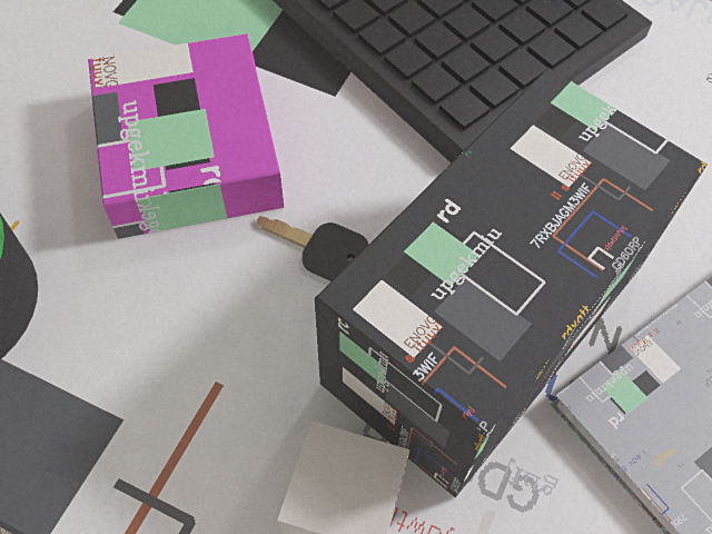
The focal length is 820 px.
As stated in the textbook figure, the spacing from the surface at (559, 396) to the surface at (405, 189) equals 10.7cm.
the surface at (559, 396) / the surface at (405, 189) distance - 10.7cm.
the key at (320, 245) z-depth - 32.3cm.
